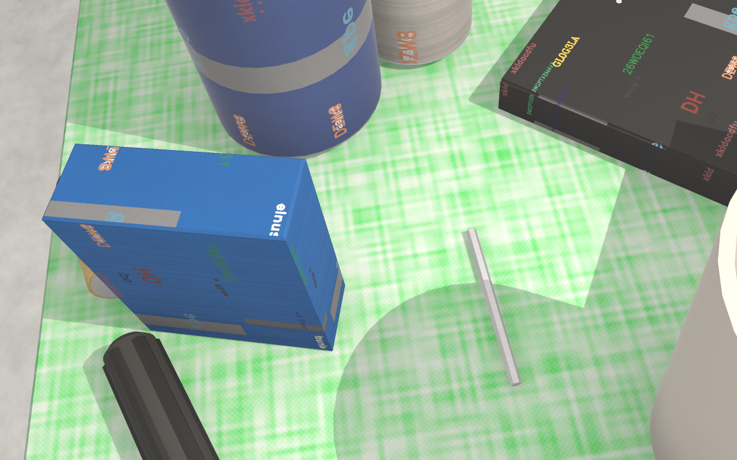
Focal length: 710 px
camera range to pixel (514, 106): 0.295 meters
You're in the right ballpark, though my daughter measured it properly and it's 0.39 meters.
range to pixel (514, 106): 0.39 meters
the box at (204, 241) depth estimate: 0.254 meters
